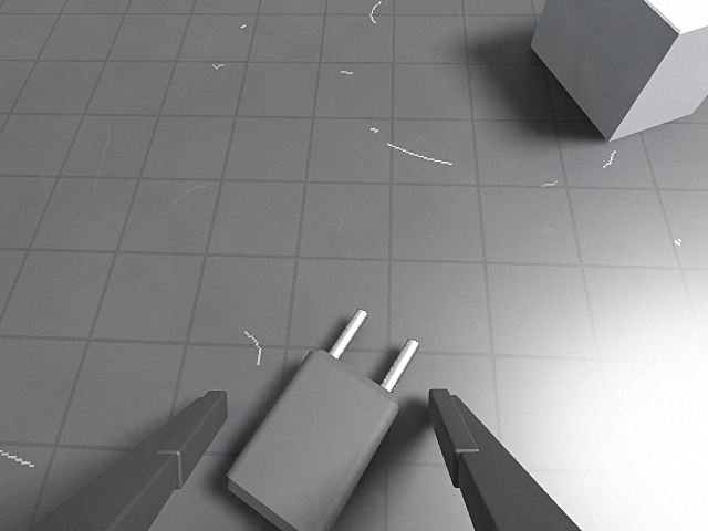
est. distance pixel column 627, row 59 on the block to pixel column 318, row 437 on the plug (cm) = 16.6
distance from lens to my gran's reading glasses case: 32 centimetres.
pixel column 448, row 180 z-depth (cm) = 18.4
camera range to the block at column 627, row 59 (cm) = 16.7
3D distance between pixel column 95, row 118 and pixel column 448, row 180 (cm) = 15.4
